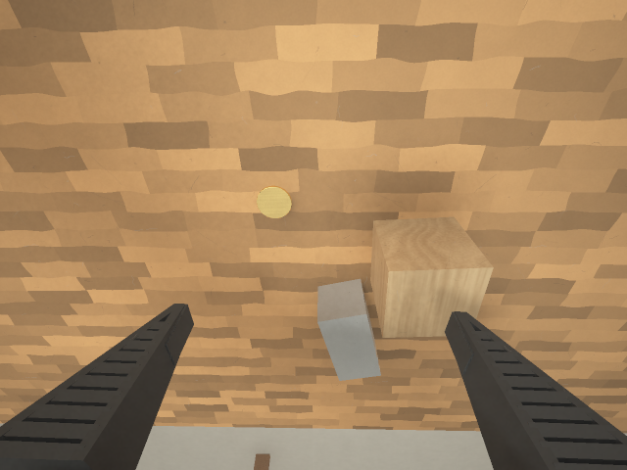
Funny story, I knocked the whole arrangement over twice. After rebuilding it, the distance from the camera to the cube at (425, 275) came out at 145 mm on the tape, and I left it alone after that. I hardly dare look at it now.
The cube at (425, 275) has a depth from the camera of 145 mm.
